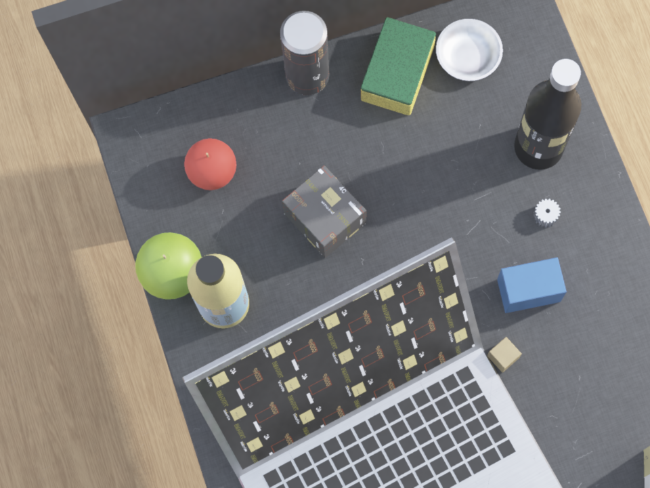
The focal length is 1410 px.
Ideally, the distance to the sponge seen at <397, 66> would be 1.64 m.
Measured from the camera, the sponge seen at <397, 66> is 1.67 m away.
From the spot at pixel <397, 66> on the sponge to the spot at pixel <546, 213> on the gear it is 0.25 m.
